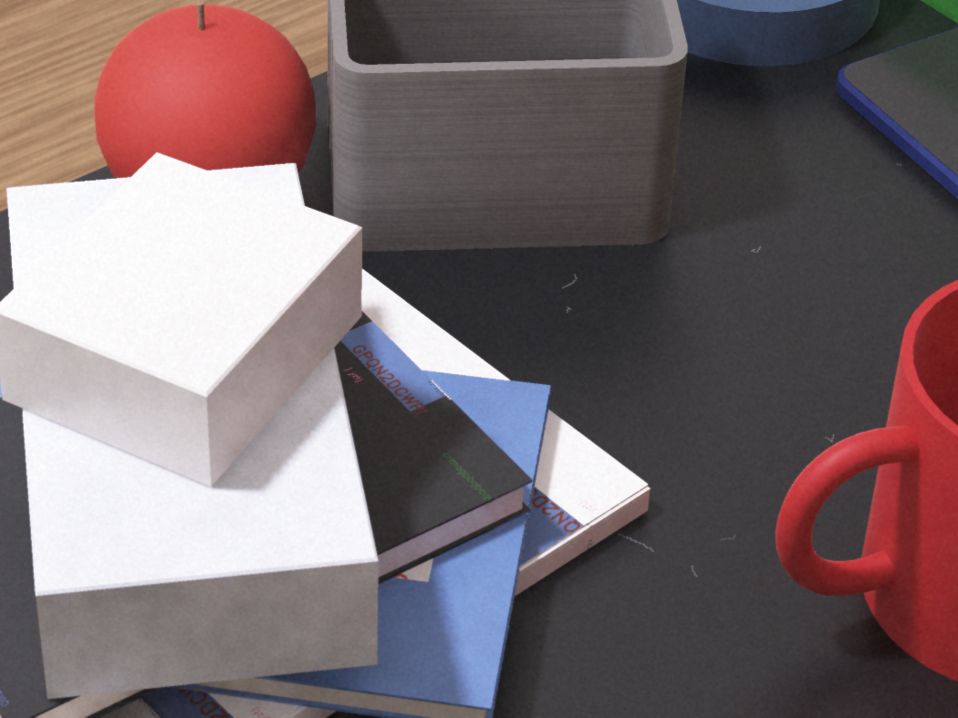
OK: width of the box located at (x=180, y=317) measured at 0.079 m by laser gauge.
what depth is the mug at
Approximately 0.721 m
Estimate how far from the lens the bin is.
Approximately 0.849 m
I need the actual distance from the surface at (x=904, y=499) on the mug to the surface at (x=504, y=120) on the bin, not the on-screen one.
Approximately 0.2 m
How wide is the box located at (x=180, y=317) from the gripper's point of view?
0.079 m
